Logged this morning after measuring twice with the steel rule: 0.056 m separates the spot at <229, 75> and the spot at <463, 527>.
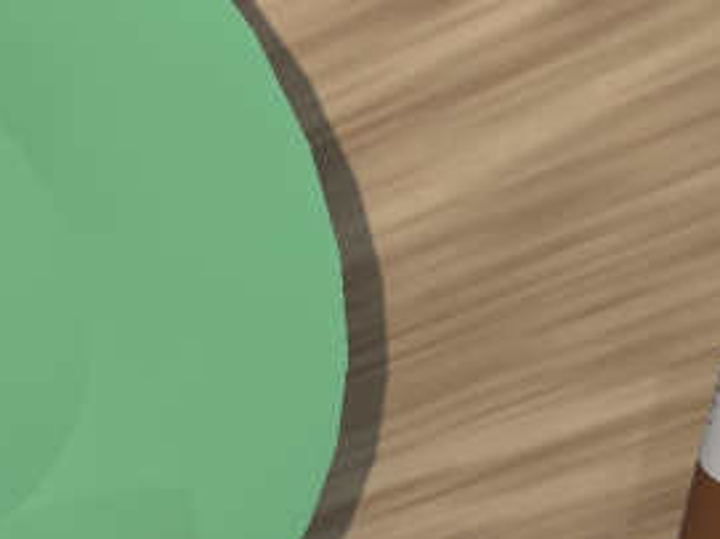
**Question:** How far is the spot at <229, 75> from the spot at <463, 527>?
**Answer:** As the crow flies, the spot at <229, 75> to the spot at <463, 527> is 0.056 m.

